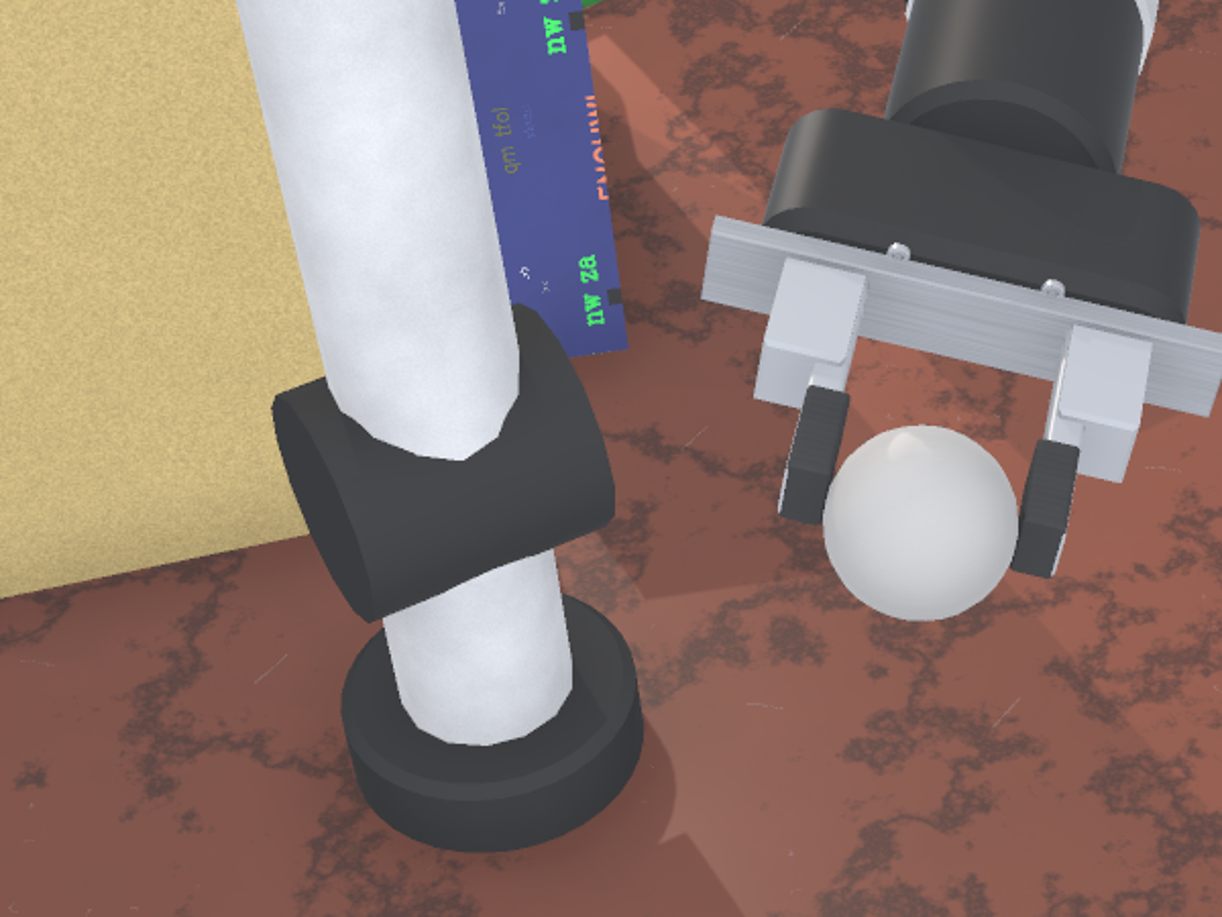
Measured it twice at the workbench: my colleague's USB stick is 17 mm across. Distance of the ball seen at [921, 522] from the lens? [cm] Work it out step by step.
Physical span ≈ 3.9 cm
Endpoints: (823, 523), (1017, 523)
Span in the image = 1017 - 823 = 194 px
Focal length ≈ 3180 px
Depth = focal length * physical span / span in the image = 3180 * 3.9 / 194 = 63.9 cm
